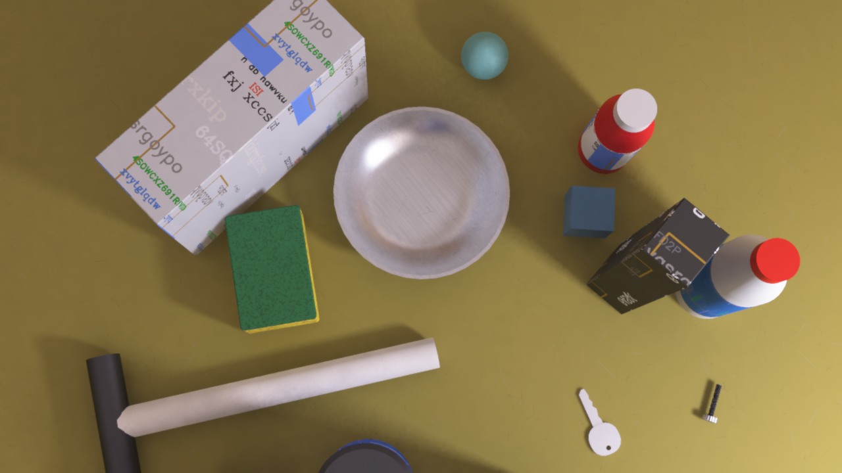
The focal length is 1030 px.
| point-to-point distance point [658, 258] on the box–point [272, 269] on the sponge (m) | 0.31 |
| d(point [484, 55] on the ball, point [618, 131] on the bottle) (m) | 0.138 |
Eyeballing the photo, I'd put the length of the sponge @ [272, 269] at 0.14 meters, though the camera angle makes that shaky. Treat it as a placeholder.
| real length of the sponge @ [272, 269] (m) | 0.095 |
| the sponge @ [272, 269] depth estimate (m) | 0.818 |
